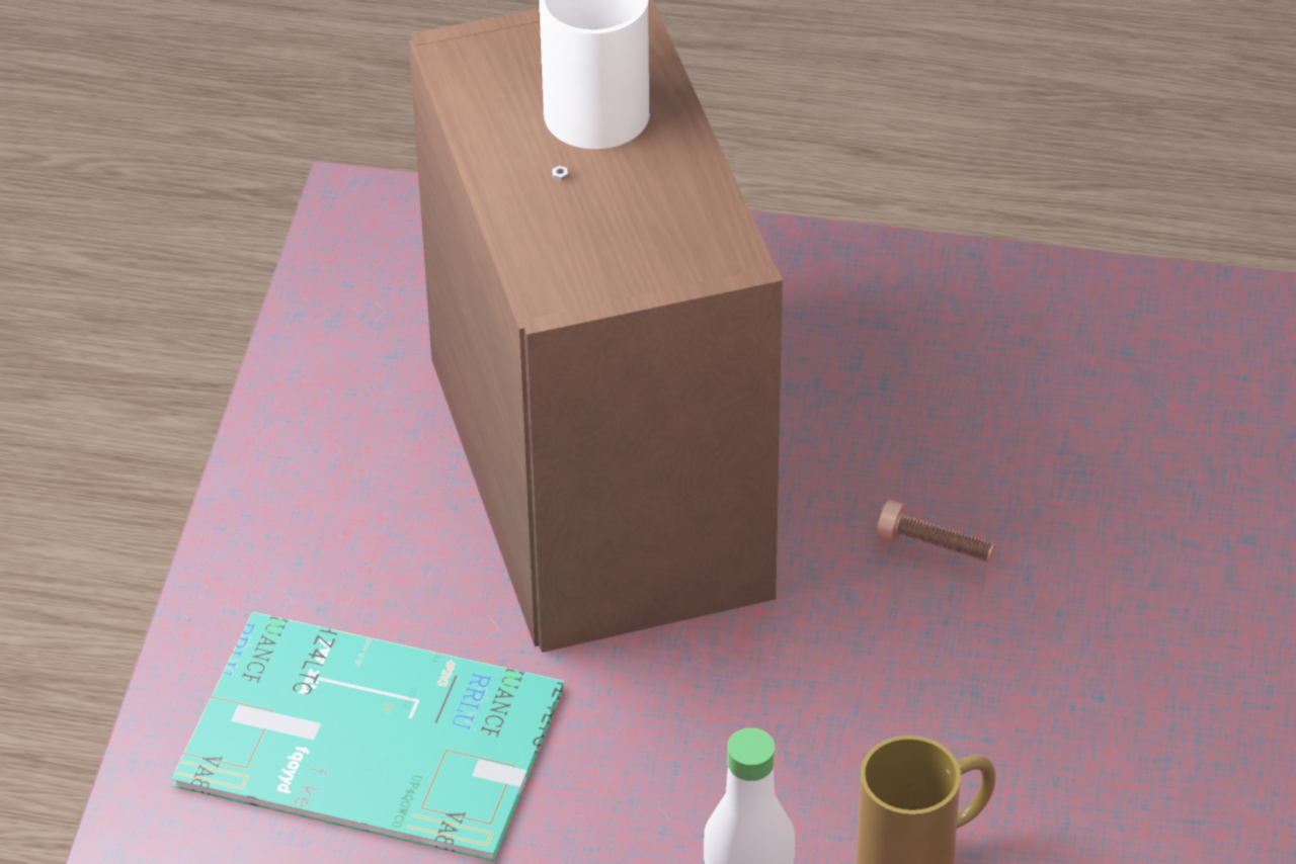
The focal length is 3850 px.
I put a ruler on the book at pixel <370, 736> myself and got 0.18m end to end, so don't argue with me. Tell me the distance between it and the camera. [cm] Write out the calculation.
Real size: about 18.0 cm (given)
Endpoints: (211, 697), (529, 771)
Size in the image = sqrt((529 - 211)^2 + (771 - 697)^2) = 326 px
Depth = focal length * real size / size in the image = 3850 * 18.0 / 326 = 212.6 cm
